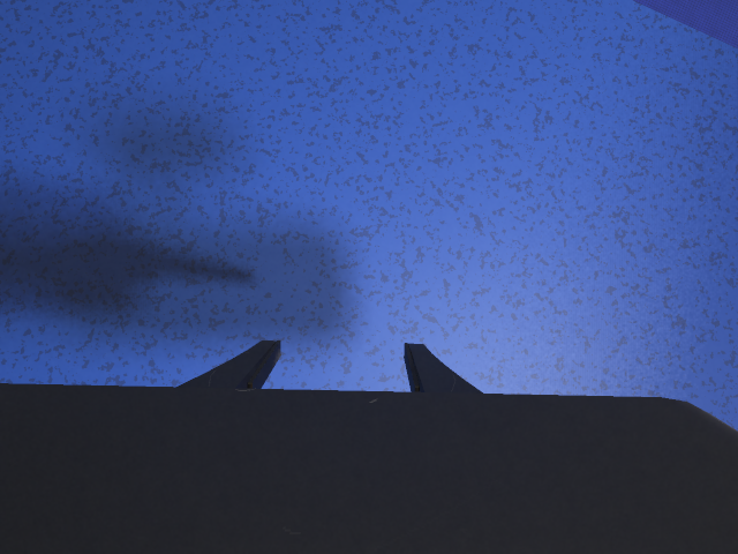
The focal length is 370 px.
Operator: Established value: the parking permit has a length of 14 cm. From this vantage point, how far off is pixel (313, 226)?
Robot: Around 23 cm
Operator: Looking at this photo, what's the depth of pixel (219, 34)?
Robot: Around 24.4 cm
